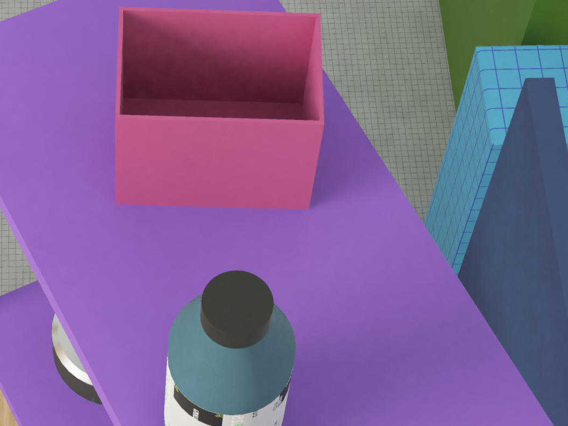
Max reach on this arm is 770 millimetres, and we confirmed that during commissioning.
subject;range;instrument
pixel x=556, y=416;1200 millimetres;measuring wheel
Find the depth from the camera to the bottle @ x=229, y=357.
771 millimetres
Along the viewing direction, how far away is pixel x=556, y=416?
1200 millimetres
